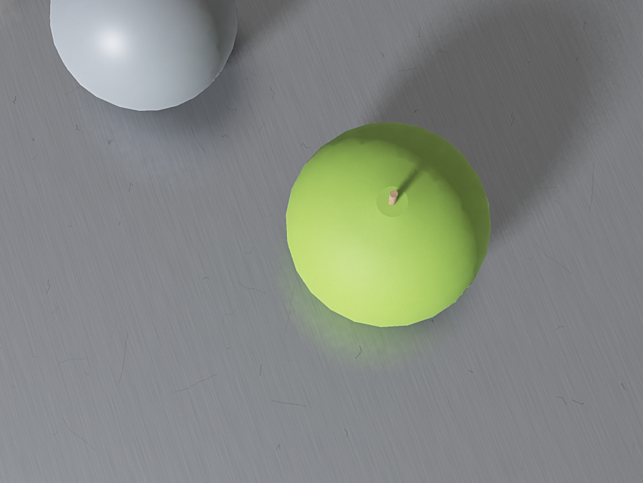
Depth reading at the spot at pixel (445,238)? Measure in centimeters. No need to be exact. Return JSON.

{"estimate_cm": 37}

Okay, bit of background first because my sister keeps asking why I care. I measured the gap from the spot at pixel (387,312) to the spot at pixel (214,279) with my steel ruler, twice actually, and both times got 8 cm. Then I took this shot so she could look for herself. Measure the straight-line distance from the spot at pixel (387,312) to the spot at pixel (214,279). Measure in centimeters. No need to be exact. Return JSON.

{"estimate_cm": 8}

